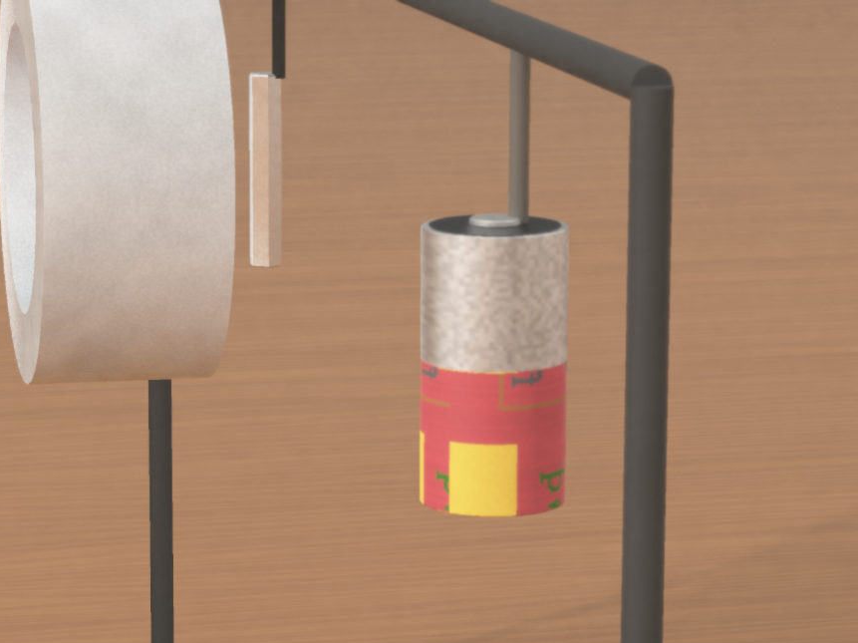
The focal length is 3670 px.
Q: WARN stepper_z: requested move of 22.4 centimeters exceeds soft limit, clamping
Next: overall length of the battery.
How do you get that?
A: Depth ≈ 64.3 cm
Endpoints: (493, 516), (494, 213)
Size in pixels = √((494 - 493)² + (516 - 213)²) = 303 px
True size = depth · size in pixels / focal length = 64.3 · 303 / 3670 = 5.3 cm
